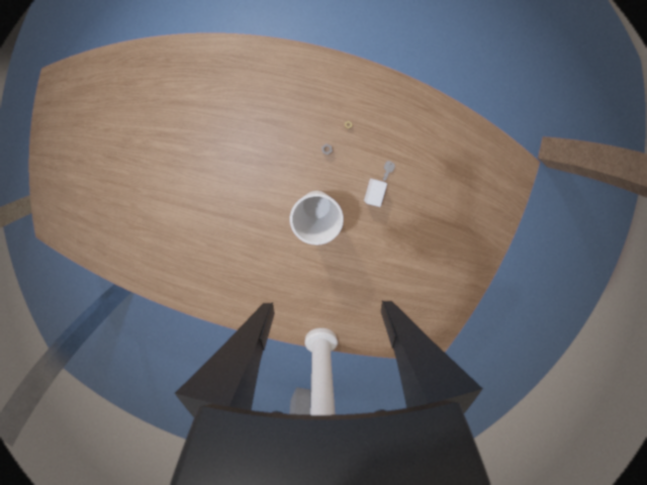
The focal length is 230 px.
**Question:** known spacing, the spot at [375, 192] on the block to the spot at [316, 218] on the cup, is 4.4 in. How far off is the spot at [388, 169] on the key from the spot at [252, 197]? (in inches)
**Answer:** 9.6 in

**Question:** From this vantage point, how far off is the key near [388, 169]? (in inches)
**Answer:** 15 in

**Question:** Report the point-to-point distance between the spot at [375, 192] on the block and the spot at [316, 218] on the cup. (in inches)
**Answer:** 4.4 in

